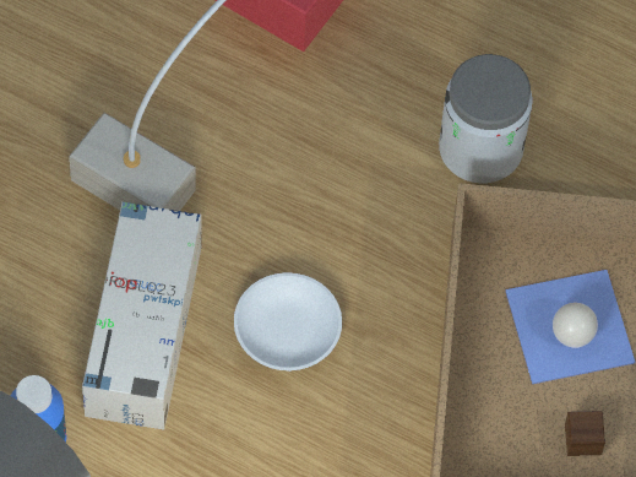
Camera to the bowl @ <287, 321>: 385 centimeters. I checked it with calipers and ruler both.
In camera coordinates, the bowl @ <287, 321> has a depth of 385 centimeters.
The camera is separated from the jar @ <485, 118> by 382 centimeters.
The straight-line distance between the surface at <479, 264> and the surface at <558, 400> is 20 centimeters.
